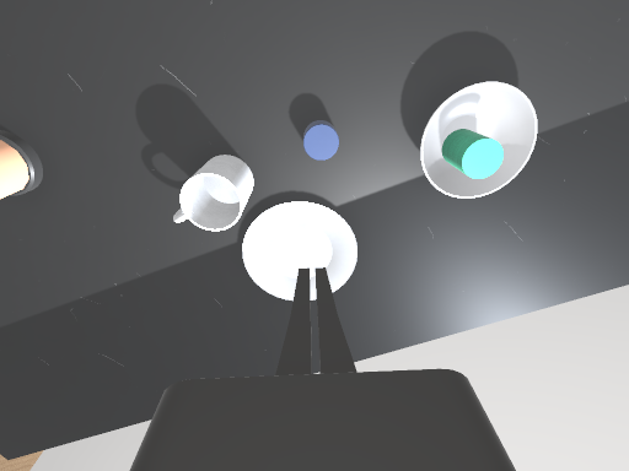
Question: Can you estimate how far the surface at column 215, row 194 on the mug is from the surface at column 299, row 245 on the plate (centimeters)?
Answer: Approximately 15.3 centimeters.

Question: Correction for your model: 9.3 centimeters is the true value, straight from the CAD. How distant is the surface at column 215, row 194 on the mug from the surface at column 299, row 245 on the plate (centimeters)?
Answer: 9.3 centimeters.

